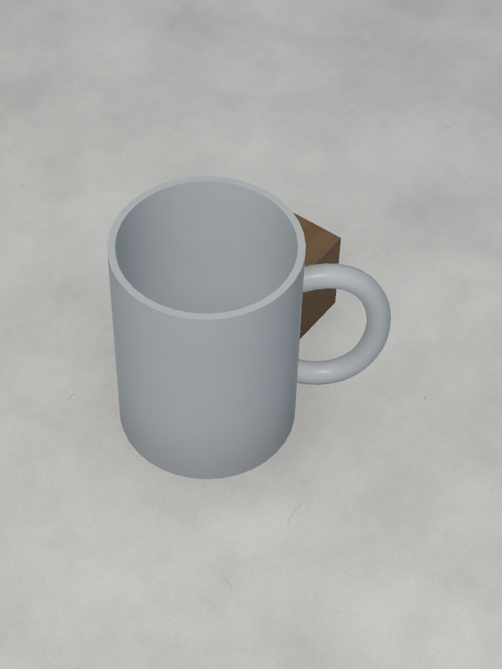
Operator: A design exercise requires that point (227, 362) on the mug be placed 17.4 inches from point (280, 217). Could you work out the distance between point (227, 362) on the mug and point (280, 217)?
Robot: 2.5 inches
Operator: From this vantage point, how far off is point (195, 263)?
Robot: 25.5 inches
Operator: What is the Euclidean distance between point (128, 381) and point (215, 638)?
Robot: 4.3 inches
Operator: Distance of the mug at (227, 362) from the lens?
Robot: 23.1 inches
